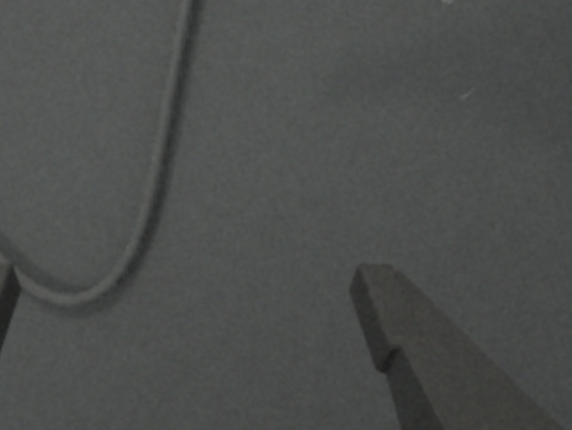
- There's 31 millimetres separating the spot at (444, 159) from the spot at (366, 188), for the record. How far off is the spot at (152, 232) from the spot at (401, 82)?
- 124 millimetres
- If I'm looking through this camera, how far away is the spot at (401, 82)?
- 195 millimetres
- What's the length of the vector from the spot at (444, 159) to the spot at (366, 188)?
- 31 millimetres
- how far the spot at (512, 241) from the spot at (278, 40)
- 121 millimetres
